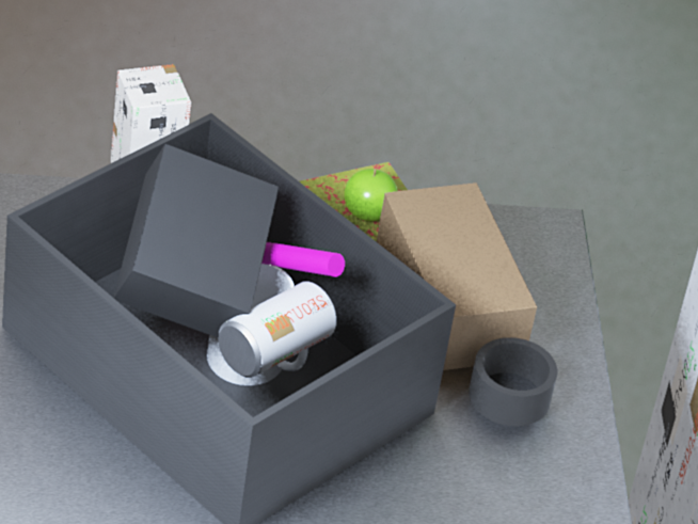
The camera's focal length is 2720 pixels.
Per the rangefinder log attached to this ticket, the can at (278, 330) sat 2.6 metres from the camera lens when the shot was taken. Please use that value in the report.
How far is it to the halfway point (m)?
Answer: That comes to 1.3 metres.
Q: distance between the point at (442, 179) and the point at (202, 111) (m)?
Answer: From the point at (442, 179) to the point at (202, 111) it is 0.38 metres.
